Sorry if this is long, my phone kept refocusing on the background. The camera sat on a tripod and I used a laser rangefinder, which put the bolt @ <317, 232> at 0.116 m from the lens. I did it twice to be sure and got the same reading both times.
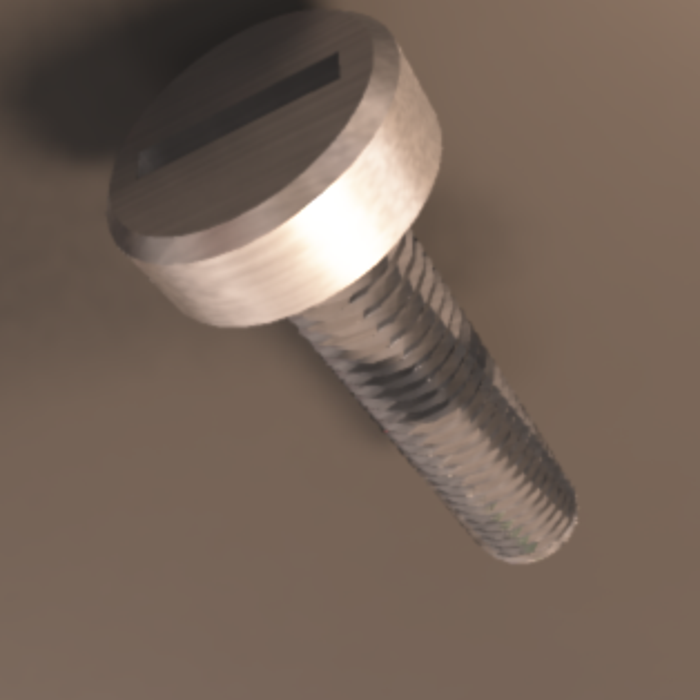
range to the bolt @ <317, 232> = 0.116 m
